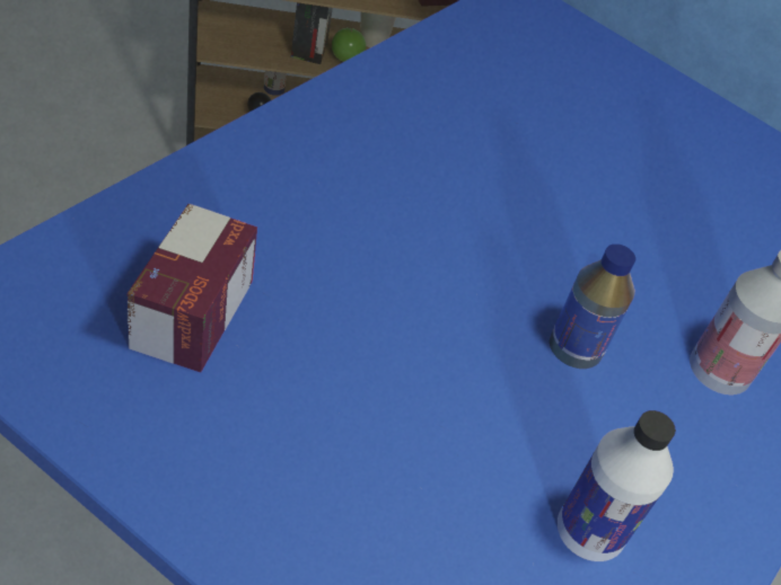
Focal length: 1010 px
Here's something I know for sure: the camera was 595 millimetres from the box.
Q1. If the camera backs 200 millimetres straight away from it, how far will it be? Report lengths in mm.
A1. 795

